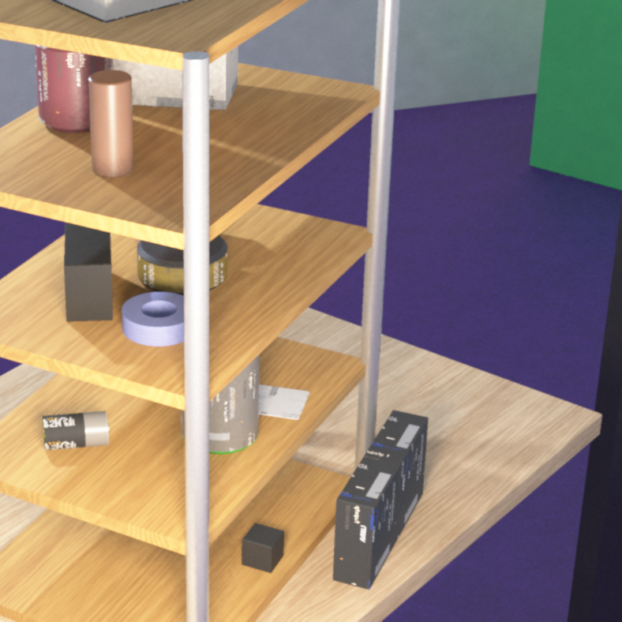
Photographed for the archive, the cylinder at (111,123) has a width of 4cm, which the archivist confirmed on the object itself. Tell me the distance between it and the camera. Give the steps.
Actual span ~ 4.0 cm, as given
Opposite edges: (90, 124), (132, 123)
Apparent span = sqrt((132 - 90)**2 + (124 - 123)**2) = 42 px
Focal length ~ 1650 px
Depth = focal length * actual span / apparent span = 1650 * 4.0 / 42 = 157.1 cm
